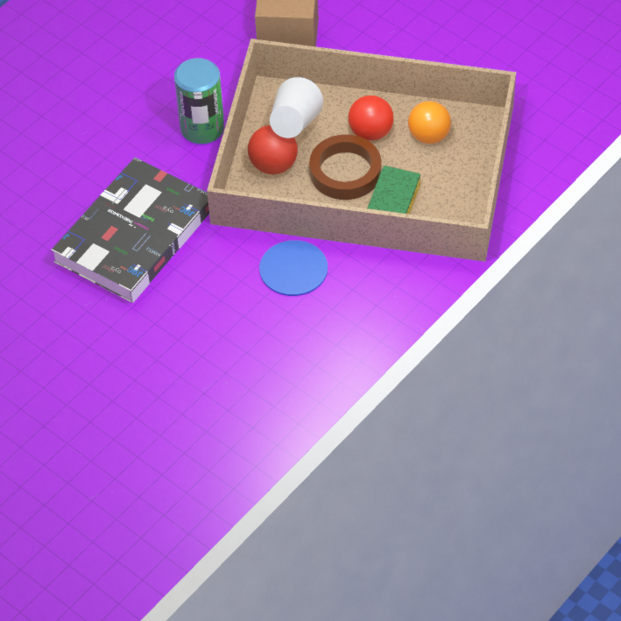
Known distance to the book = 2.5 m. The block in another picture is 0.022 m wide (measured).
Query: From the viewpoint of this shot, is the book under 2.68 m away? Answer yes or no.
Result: Yes.
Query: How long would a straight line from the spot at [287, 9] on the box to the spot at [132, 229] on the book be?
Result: 0.38 m.
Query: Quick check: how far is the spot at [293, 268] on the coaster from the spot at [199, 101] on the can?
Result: 0.25 m.
